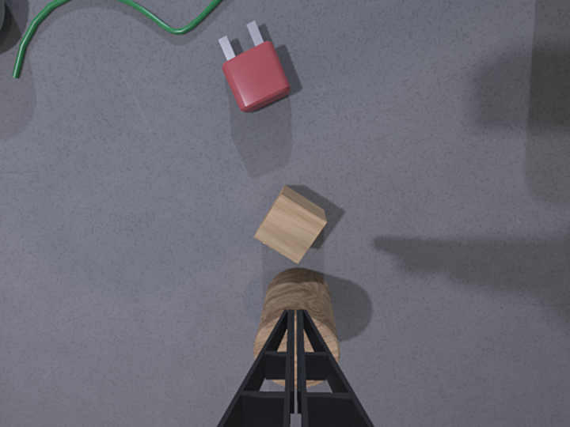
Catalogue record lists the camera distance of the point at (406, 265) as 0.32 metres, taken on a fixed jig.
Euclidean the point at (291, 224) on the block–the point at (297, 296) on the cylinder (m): 0.066
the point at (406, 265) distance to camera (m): 0.32
